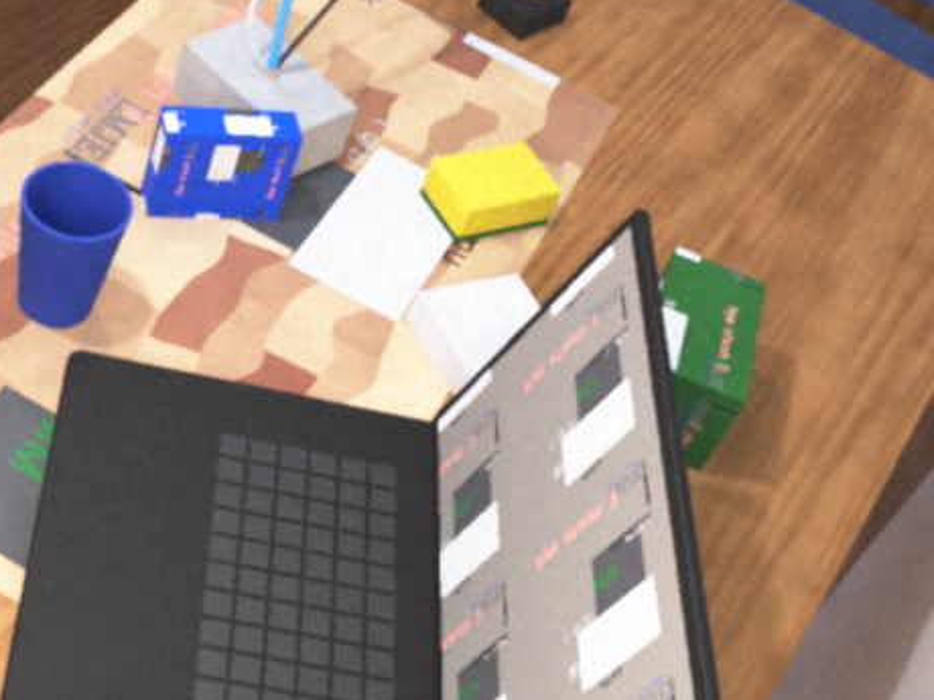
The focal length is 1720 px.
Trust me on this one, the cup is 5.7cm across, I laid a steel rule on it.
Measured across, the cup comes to 5.7cm.
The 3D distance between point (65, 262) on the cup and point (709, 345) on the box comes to 39.4cm.
